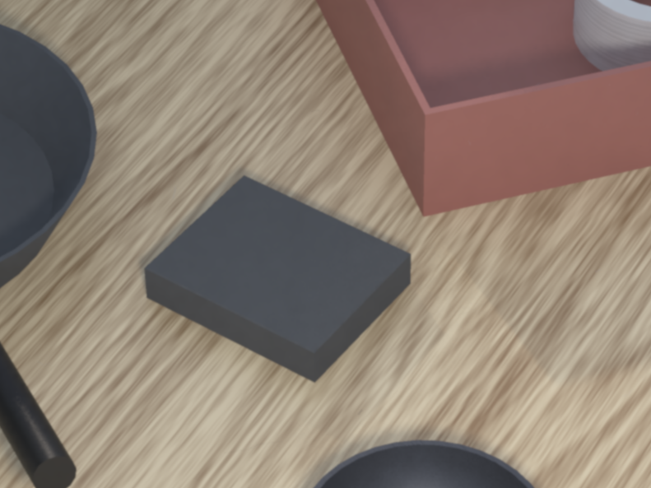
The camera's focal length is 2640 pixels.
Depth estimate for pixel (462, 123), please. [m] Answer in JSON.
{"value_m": 1.43}
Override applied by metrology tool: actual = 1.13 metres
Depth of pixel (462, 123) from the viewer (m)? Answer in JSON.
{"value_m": 1.13}
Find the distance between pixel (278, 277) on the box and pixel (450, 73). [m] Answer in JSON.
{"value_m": 0.17}
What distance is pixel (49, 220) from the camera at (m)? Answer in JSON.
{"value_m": 1.11}
